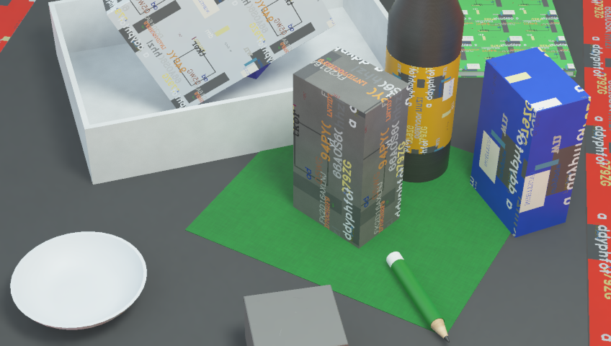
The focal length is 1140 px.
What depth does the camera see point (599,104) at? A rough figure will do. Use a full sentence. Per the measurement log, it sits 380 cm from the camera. The camera sees point (599,104) at a depth of 380 cm.
